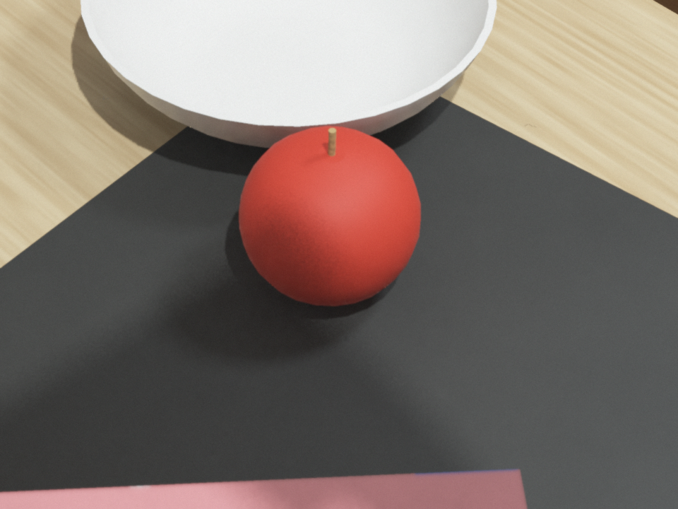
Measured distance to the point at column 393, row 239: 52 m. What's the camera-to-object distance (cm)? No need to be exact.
That 52 m doesn't fit this picture. I'd estimate 52 centimeters.
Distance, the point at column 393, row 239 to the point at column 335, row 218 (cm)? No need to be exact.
Just about 2 centimeters.
